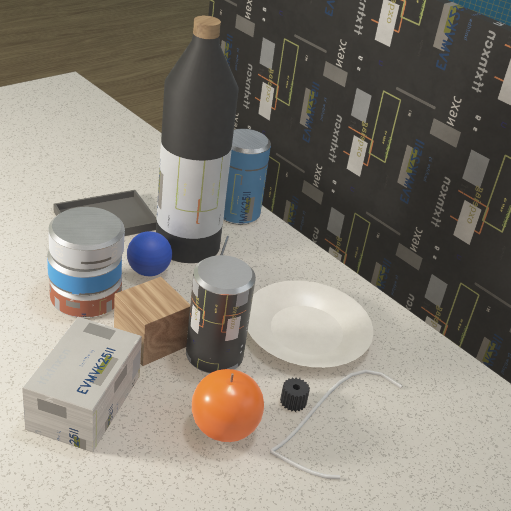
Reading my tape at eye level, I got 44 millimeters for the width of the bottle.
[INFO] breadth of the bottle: 44 millimeters
